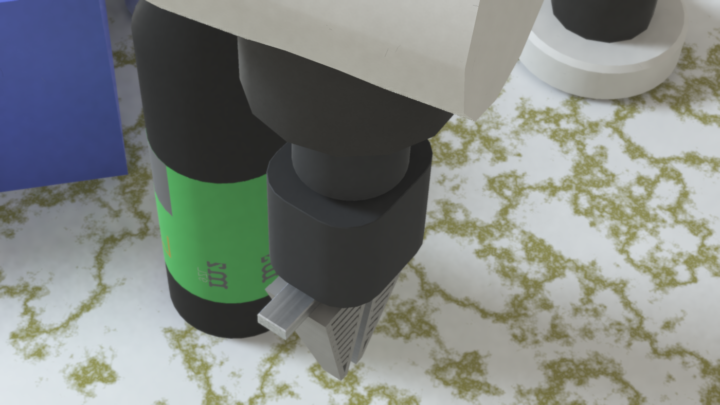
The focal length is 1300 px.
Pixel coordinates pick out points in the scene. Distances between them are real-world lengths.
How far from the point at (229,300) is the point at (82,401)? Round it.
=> 11 cm.
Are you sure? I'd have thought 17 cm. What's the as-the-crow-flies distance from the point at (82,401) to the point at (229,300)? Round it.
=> 11 cm.
